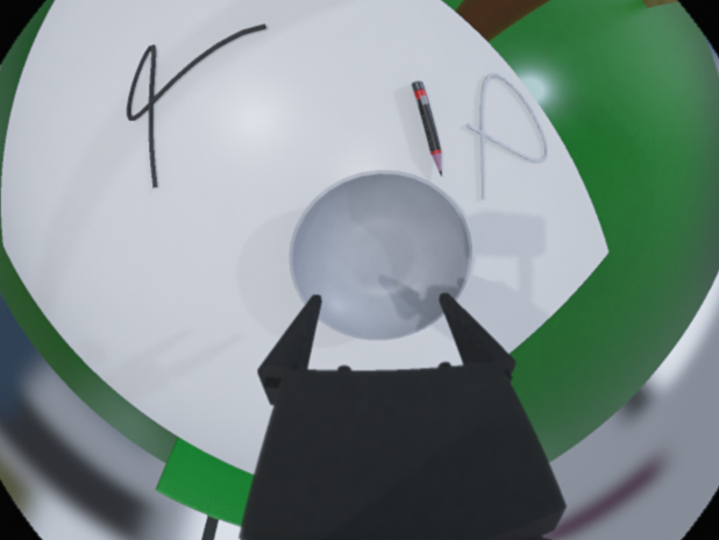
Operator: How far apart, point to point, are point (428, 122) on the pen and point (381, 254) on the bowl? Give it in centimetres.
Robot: The segment joining point (428, 122) on the pen and point (381, 254) on the bowl has a length of 13 cm.
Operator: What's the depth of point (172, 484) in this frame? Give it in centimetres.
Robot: Along the camera's viewing axis, point (172, 484) is 70.2 cm out.
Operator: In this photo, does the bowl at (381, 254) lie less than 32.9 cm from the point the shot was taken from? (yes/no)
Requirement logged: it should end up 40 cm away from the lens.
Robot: yes
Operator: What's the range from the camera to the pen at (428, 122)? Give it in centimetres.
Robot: Seen from the camera, the pen at (428, 122) lies at a depth of 19.1 cm.
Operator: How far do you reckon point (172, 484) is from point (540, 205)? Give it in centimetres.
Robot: As the crow flies, point (172, 484) to point (540, 205) is 162.9 cm.
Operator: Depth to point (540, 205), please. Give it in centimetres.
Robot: The camera depth at point (540, 205) is 22.9 cm.
